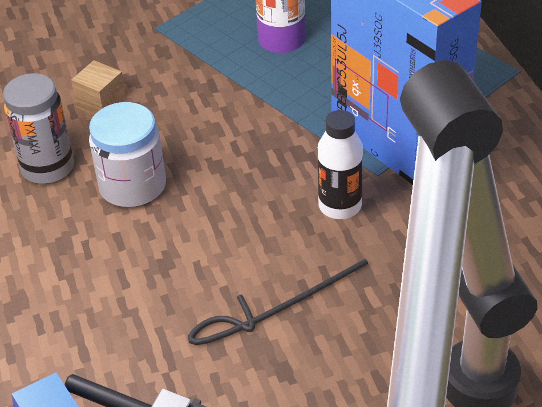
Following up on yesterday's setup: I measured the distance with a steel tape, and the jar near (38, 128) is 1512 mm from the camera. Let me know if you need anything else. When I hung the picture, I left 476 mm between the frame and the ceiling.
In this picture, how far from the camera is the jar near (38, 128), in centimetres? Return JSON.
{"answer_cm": 151.2}
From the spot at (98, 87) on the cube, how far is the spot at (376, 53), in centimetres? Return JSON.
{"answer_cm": 41.9}
